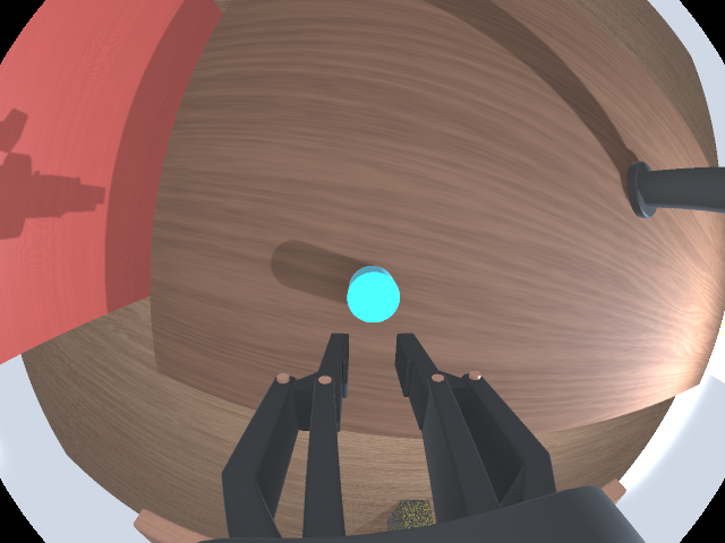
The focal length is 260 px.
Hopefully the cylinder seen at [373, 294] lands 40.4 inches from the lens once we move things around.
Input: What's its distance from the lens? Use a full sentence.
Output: The z-distance from the camera to the cylinder seen at [373, 294] is 8.5 inches.
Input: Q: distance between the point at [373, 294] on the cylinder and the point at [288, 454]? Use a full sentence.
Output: The distance from the point at [373, 294] on the cylinder to the point at [288, 454] is 6.2 inches.
